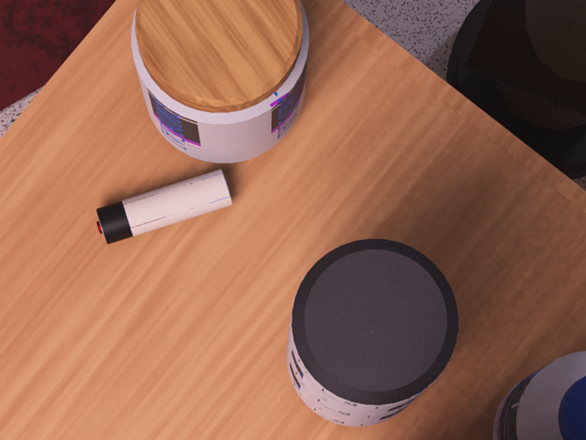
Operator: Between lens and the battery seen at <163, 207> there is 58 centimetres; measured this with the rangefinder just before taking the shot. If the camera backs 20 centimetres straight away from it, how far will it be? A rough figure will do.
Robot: 78 centimetres
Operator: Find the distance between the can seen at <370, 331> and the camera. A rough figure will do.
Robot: 49 centimetres
